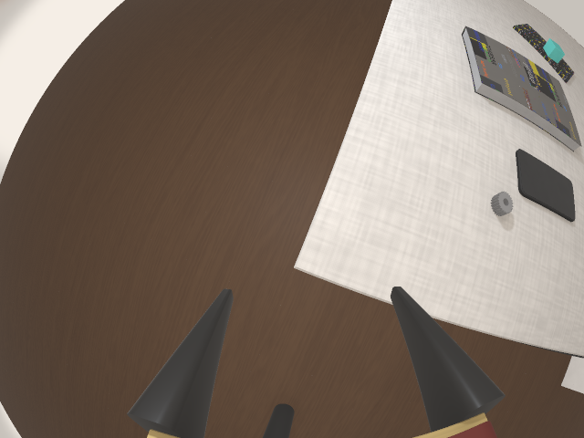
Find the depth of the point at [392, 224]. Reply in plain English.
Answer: The point at [392, 224] sits about 0.227 m away.
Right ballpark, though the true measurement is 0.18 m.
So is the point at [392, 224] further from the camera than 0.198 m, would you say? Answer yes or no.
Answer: no
